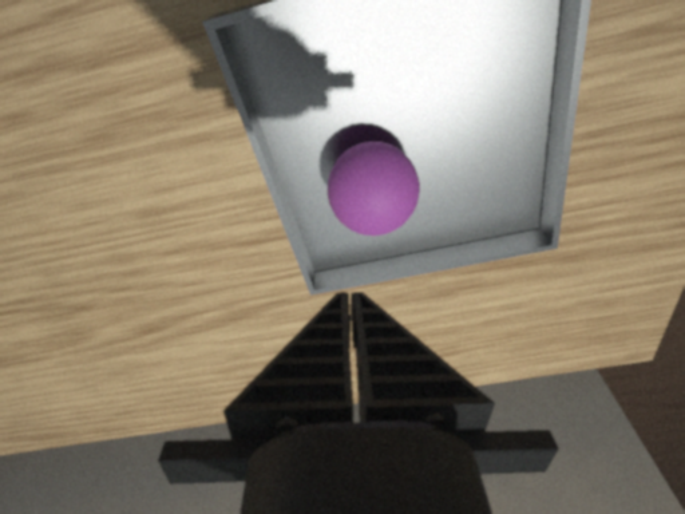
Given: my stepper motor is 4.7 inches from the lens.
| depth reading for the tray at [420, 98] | 11.2 inches |
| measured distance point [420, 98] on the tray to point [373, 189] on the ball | 3.2 inches |
